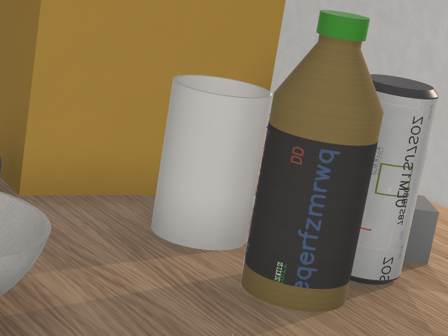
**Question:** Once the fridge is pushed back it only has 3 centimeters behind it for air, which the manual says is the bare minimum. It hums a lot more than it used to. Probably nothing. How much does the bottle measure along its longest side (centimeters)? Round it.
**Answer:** 18 centimeters

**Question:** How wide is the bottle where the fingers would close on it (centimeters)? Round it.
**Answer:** 7 centimeters

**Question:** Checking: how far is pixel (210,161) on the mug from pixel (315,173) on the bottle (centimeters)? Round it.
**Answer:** 11 centimeters

